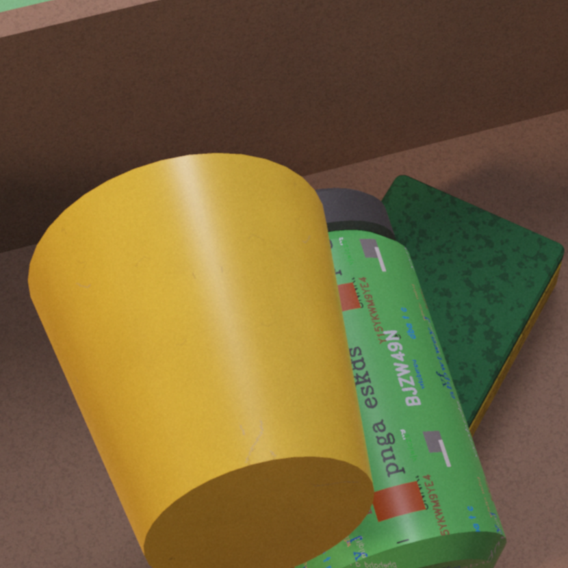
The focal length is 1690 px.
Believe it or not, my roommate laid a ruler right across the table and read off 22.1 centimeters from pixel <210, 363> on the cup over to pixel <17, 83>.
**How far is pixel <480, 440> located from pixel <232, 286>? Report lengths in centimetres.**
24.1 centimeters

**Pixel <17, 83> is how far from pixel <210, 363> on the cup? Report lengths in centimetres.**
22.1 centimeters

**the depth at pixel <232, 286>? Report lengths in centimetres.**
58.9 centimeters

